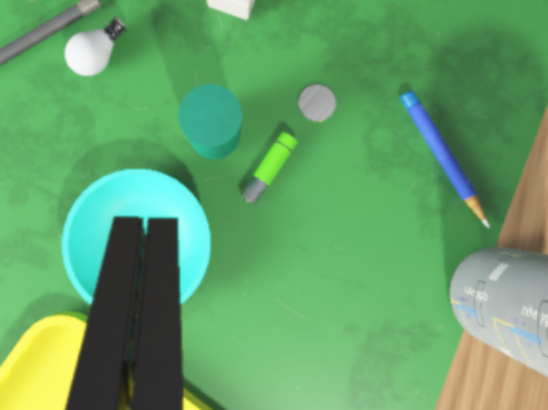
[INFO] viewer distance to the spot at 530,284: 27 centimetres
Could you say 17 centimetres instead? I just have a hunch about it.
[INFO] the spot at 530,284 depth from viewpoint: 27 centimetres
